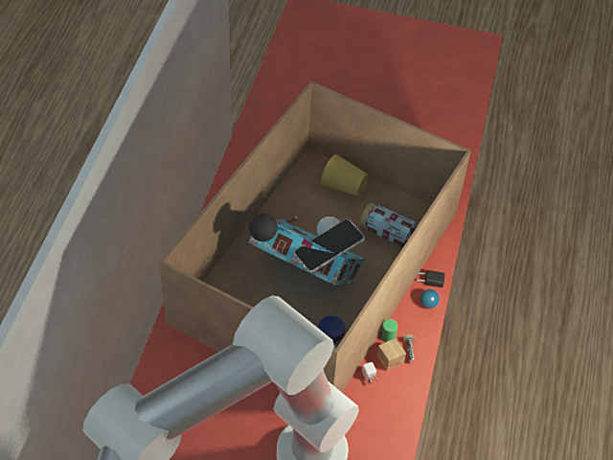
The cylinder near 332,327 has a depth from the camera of 2.28 meters.
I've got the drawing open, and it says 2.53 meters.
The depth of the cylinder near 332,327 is 2.53 meters.
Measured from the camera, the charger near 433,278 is 2.63 meters away.
